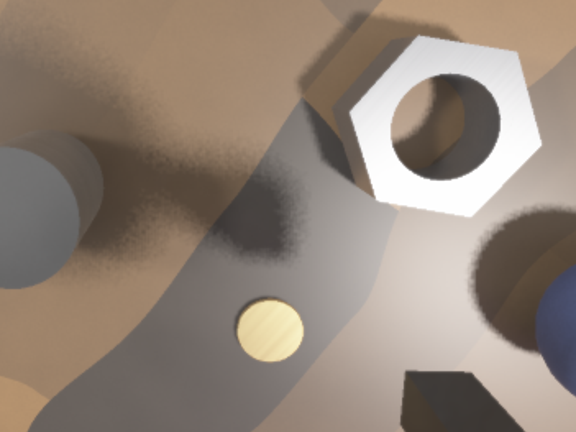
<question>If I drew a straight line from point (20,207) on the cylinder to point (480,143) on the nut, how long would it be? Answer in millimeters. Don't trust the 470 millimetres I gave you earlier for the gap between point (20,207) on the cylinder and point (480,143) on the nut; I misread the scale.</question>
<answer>About 111 millimetres.</answer>
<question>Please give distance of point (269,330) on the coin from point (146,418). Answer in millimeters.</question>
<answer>Somewhere around 45 millimetres.</answer>
